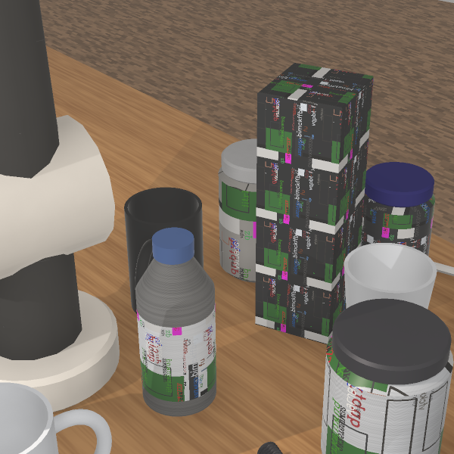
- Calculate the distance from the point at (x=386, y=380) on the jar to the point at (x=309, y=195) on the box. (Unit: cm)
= 18.4
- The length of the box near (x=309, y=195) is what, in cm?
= 22.9
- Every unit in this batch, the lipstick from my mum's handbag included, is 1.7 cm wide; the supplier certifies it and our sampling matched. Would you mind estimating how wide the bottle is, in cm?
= 5.7
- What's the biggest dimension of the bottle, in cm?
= 14.9
